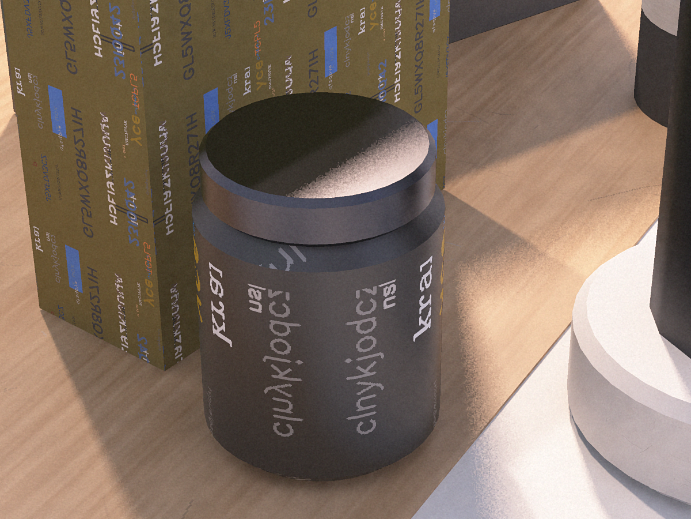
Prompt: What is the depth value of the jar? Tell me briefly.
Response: The camera sees the jar at a depth of 46.8 cm.

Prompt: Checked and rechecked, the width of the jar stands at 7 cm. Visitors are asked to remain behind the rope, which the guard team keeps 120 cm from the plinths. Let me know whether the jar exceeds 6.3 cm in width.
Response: Yes.

